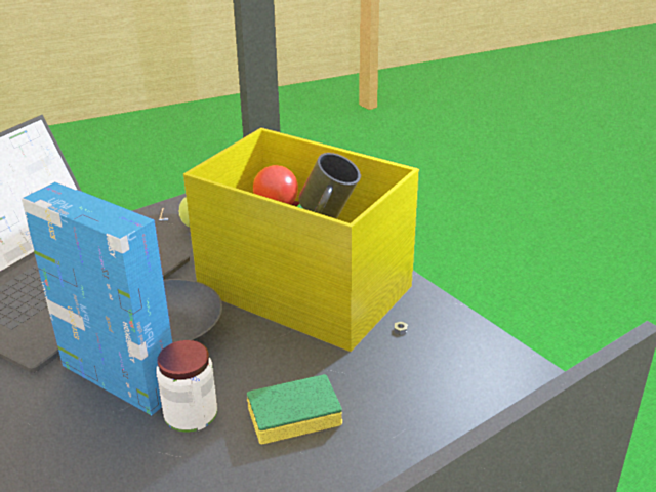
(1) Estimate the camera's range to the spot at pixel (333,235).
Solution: 43.2 inches
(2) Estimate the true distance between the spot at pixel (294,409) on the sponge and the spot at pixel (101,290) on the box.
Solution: 11.6 inches
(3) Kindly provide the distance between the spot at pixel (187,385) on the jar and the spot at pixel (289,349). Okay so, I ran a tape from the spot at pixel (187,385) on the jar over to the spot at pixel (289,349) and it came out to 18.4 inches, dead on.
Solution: 18.4 inches
